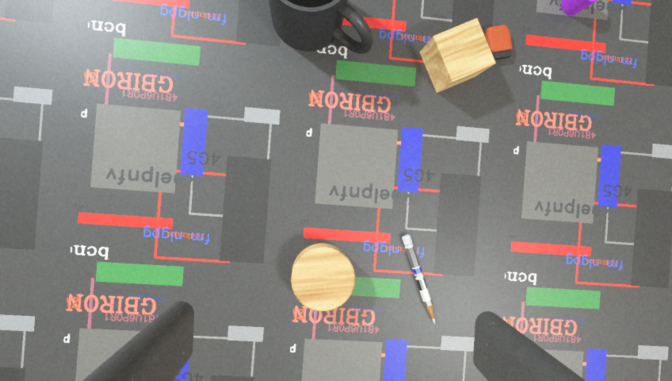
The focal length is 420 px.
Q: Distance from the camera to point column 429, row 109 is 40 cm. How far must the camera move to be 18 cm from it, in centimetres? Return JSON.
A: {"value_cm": 22}
